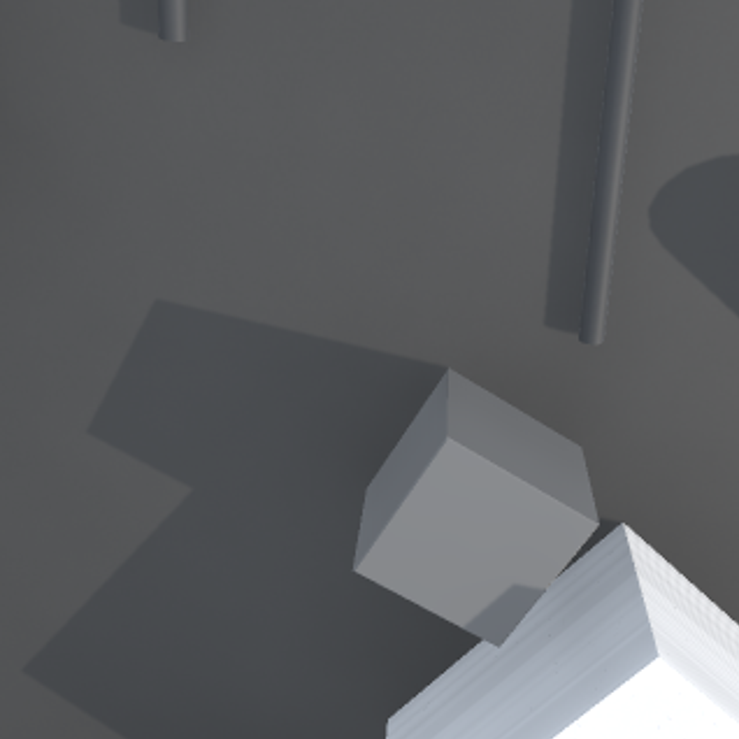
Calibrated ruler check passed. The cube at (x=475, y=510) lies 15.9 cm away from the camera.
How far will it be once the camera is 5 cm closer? 10.9 cm
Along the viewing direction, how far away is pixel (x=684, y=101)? approximately 16.2 cm
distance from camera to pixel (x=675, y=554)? approximately 19.1 cm
